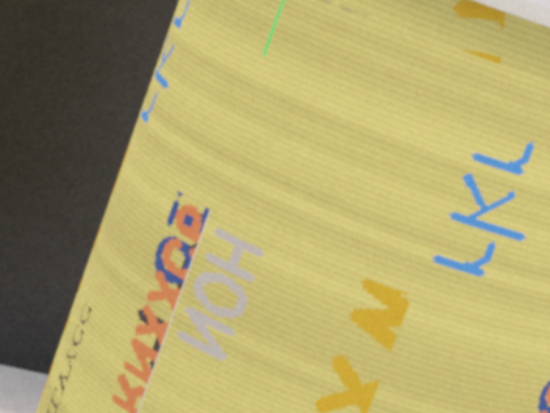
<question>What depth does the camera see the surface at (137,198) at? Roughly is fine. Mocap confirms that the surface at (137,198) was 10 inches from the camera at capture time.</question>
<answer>10 inches.</answer>
